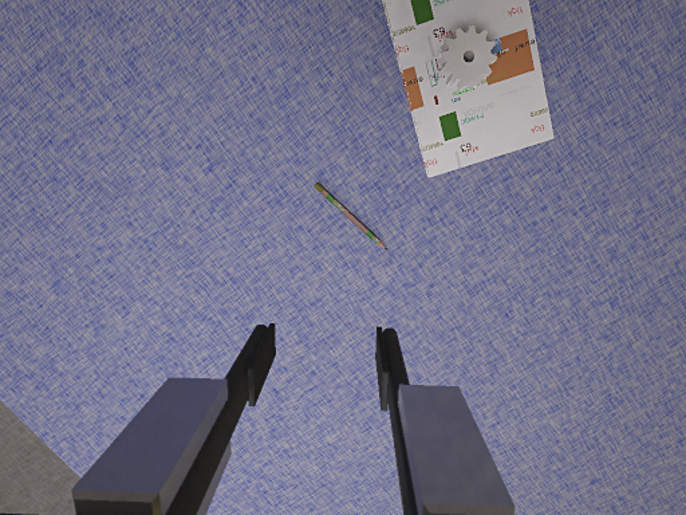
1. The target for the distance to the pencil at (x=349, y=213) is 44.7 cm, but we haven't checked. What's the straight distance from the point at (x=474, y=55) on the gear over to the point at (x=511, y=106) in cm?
6.8 cm.
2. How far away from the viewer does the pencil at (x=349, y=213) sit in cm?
43.4 cm.
